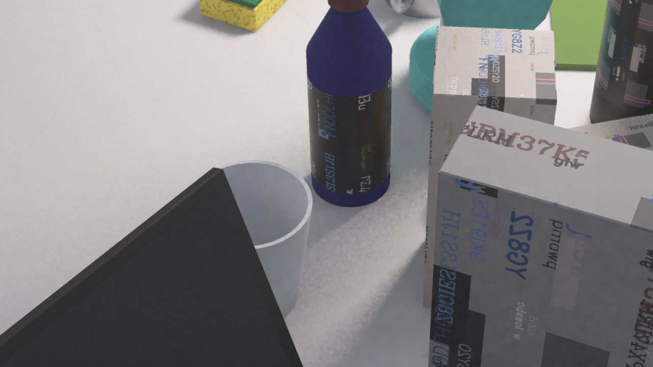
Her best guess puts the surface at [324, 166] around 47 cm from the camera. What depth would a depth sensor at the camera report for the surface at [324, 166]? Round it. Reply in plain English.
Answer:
Relative to the camera, the surface at [324, 166] sits at a depth of 97 cm.
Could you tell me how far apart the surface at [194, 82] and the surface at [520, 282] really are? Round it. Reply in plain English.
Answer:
As the crow flies, the surface at [194, 82] to the surface at [520, 282] is 56 cm.
